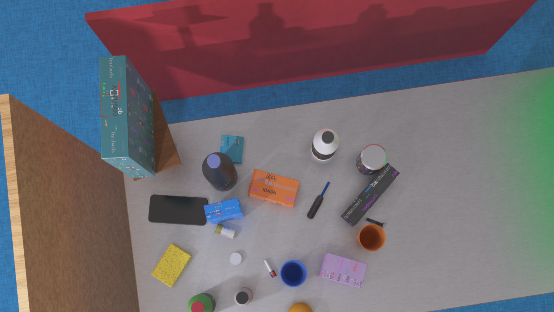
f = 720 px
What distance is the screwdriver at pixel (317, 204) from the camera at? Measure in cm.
Roughly 188 centimetres
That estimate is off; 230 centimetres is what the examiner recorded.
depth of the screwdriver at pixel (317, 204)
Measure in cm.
230 centimetres
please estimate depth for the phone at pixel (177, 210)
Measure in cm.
Roughly 231 centimetres
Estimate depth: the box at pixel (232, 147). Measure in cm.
Roughly 233 centimetres
